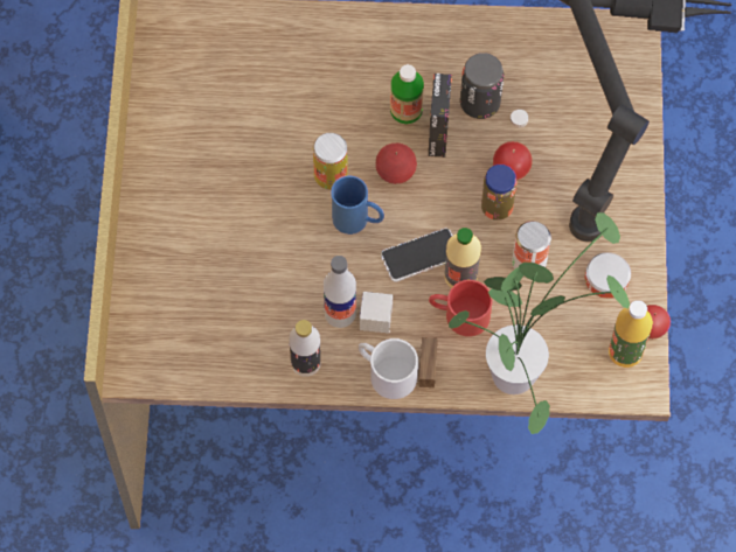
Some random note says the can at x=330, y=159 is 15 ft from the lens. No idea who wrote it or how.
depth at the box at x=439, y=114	14 ft.
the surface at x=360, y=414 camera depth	16 ft.
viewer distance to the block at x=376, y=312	13 ft.
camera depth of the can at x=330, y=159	14 ft.
